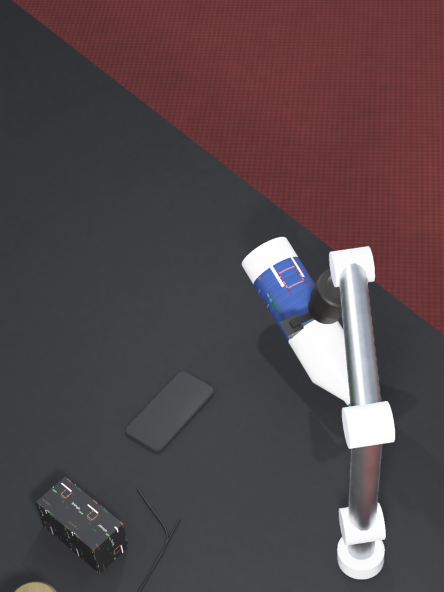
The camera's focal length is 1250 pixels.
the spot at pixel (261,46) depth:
4 m.
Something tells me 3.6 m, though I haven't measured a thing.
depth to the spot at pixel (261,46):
4 m.
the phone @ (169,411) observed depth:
2.1 m.
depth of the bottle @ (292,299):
2 m.
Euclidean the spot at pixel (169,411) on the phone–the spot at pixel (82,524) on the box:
0.3 m.
